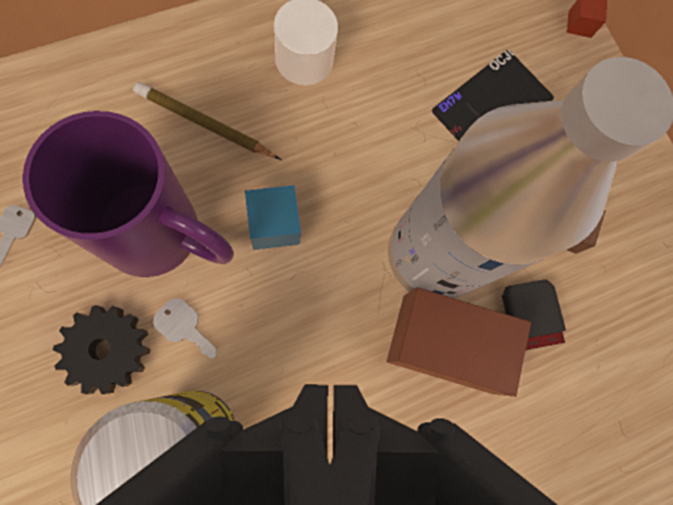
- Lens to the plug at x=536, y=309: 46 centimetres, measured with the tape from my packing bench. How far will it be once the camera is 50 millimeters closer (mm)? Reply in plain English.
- It works out to 410 millimeters.
